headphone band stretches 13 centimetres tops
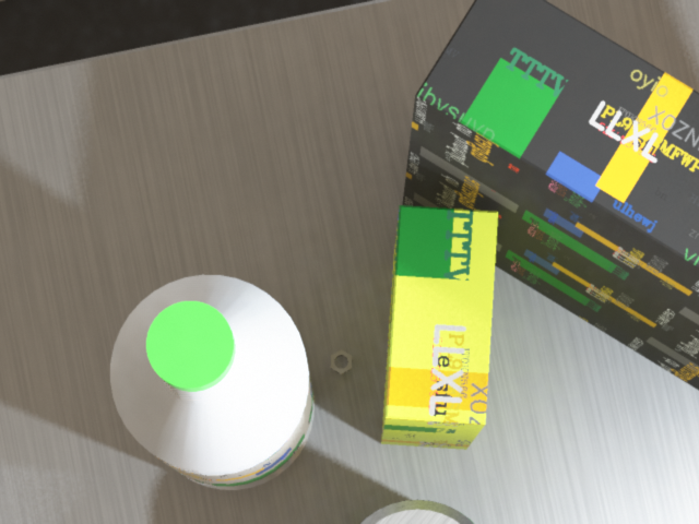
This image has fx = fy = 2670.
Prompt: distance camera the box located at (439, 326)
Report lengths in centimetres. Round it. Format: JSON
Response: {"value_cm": 104}

